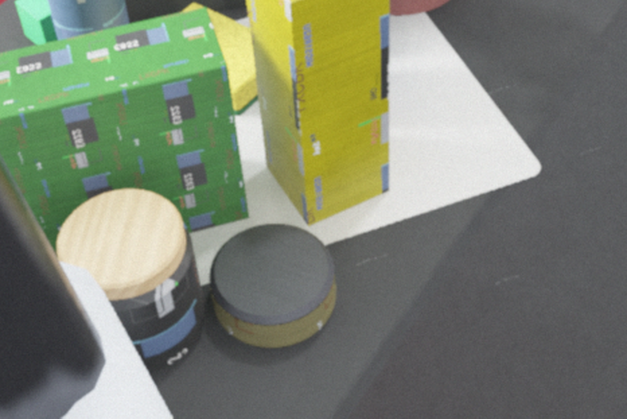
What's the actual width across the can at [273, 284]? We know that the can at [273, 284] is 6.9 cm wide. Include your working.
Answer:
True span ~ 6.9 cm (given)
There's nothing to calculate: the width is 6.9 cm.
